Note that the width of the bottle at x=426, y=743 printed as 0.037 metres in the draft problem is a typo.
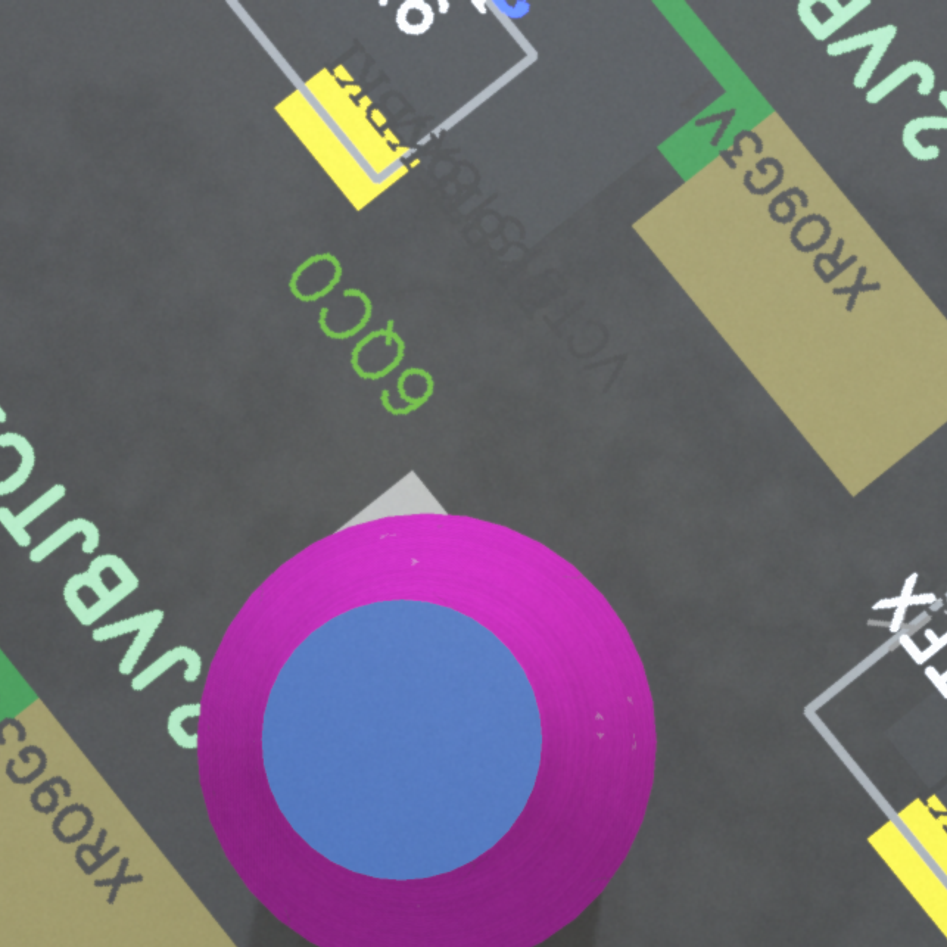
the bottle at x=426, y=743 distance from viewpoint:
0.21 metres
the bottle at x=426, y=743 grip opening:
0.059 metres
